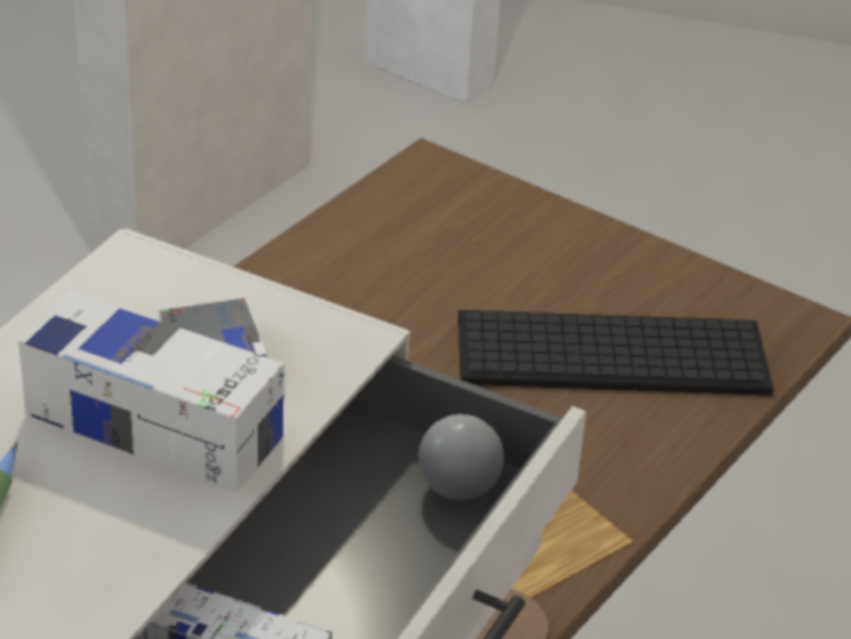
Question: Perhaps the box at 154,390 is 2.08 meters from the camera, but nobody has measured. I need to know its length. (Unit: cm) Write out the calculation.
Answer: Distance ~ 137.6 cm
Endpoints: (17, 342), (282, 436)
Size in the image = sqrt((282 - 17)**2 + (436 - 342)**2) = 281 px
Focal length ~ 1860 px
Actual size = distance * size in the image / focal length = 137.6 * 281 / 1860 = 20.8 cm
